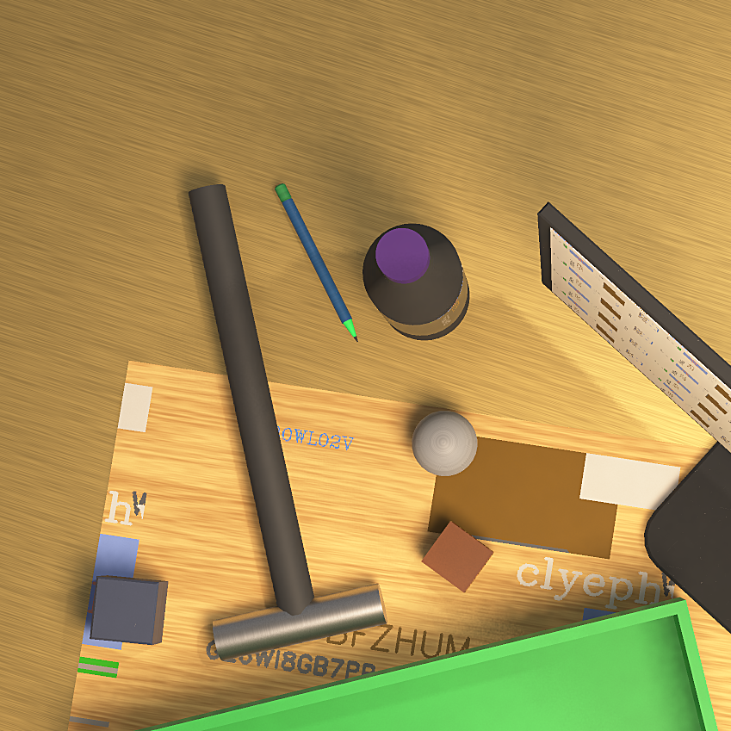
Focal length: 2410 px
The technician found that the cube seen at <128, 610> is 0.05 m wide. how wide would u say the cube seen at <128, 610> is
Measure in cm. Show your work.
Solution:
Real size ≈ 5.0 cm (your figure)
There's nothing to calculate: the width is 5.0 cm.
